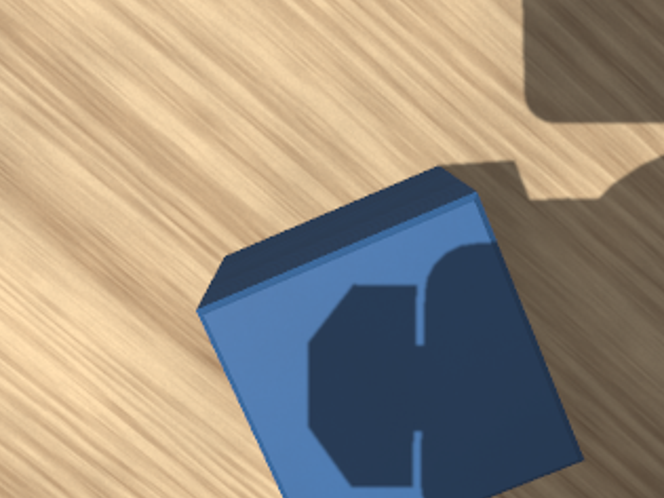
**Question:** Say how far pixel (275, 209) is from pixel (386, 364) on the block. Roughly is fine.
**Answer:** 7cm

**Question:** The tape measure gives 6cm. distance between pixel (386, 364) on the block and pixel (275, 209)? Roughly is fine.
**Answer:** 6cm

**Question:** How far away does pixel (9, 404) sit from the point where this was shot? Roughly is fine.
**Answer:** 21cm

